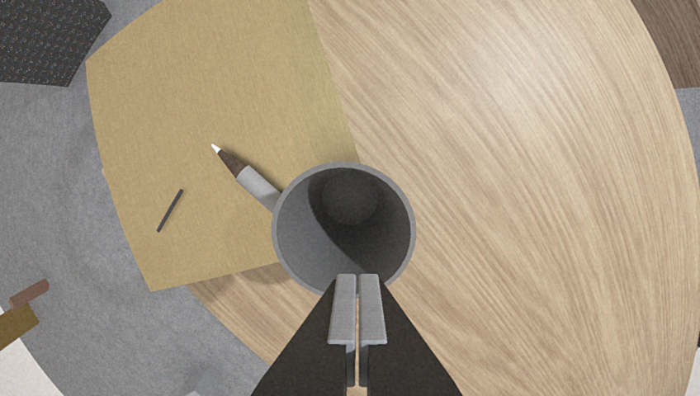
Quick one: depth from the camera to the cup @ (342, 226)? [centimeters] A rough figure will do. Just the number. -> 25
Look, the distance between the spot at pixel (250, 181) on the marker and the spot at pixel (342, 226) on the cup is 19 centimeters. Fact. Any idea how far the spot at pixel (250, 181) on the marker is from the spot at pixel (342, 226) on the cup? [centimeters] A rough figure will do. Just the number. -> 19
